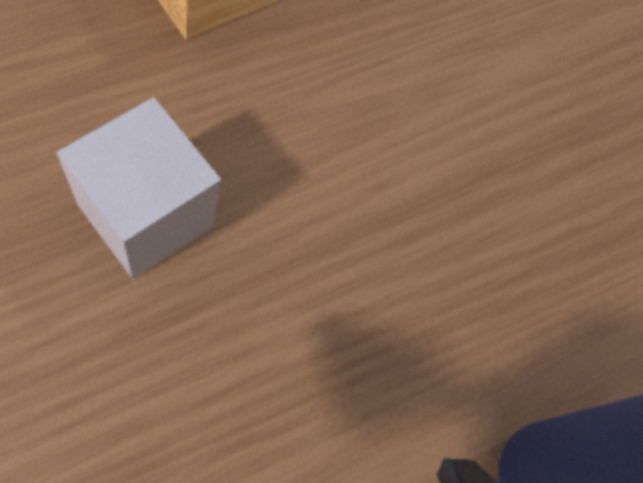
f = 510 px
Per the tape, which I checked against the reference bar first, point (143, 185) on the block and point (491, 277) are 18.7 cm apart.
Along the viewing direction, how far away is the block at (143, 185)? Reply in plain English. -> The depth is 20.3 cm.
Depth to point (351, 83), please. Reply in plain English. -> Depth: 31.5 cm.
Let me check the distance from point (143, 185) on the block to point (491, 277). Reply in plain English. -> Based on your figure, 18.7 cm.
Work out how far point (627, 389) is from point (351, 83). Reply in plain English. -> I get 21.7 cm.
